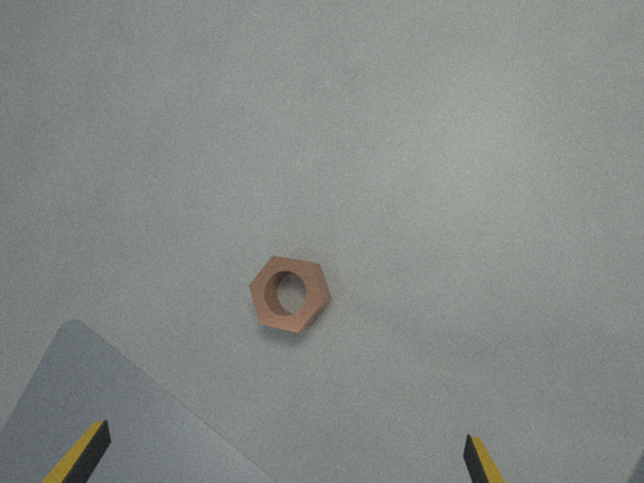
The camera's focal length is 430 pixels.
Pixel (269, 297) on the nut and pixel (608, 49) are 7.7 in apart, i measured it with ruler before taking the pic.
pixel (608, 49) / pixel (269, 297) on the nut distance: 7.7 in
